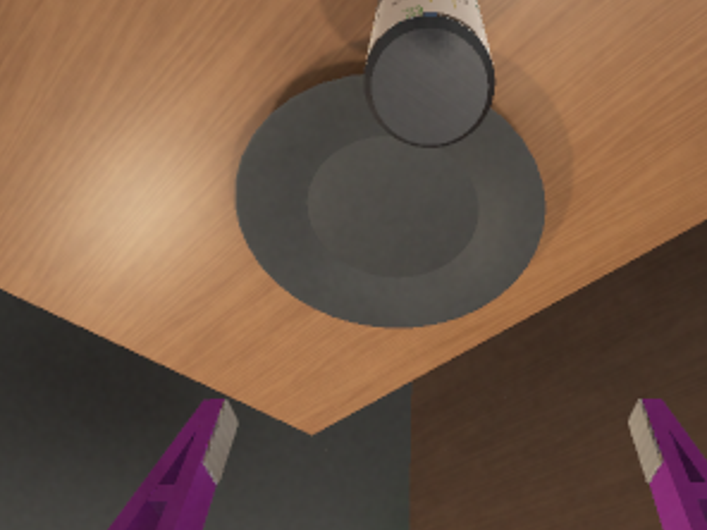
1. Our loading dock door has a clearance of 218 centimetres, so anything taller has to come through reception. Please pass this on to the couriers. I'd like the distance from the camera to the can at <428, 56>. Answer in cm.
25
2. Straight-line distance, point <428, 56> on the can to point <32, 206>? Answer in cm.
40
